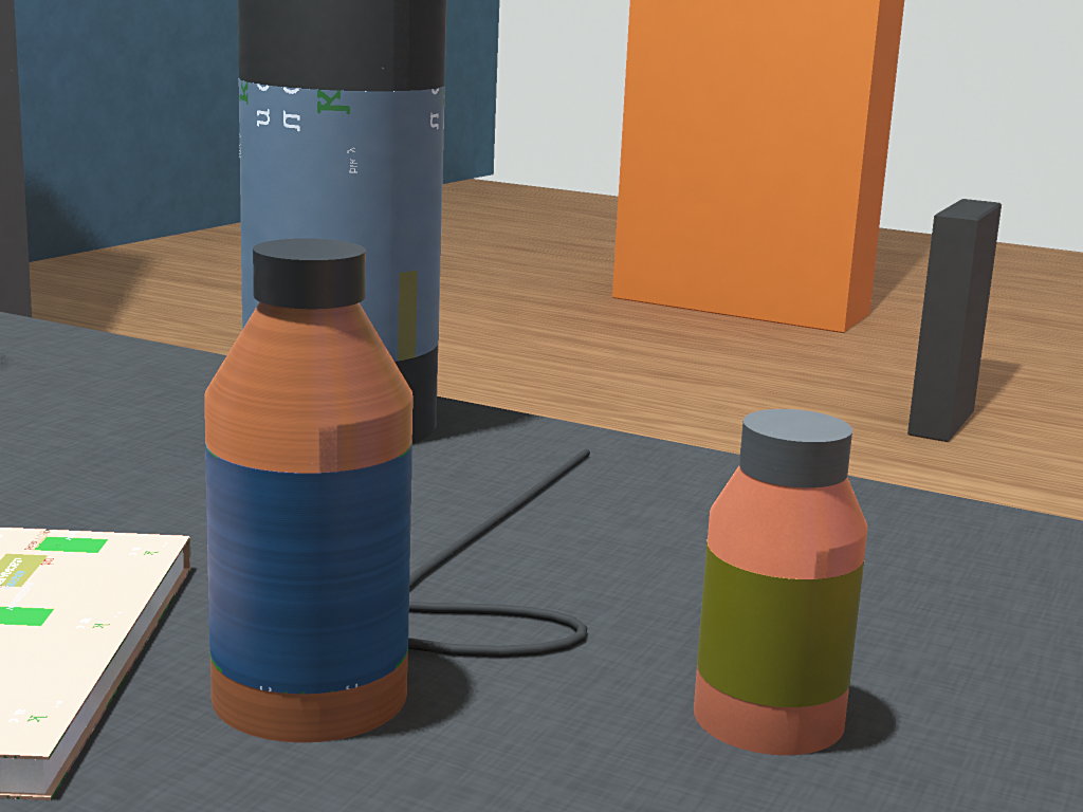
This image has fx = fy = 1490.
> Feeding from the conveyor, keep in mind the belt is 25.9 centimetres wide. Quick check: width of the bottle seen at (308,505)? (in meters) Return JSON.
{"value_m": 0.055}
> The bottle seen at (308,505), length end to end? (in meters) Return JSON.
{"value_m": 0.138}
